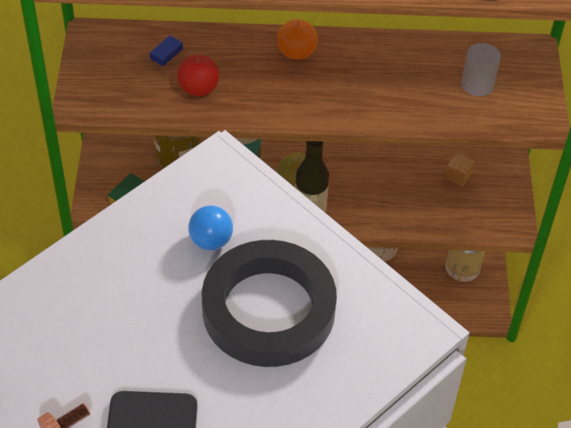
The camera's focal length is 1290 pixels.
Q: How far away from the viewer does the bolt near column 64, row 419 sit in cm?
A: 102.3
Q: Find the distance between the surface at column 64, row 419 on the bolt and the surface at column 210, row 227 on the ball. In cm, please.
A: 21.1
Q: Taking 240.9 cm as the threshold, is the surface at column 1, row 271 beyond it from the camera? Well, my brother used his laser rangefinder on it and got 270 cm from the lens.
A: yes
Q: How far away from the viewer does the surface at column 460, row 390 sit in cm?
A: 255.7
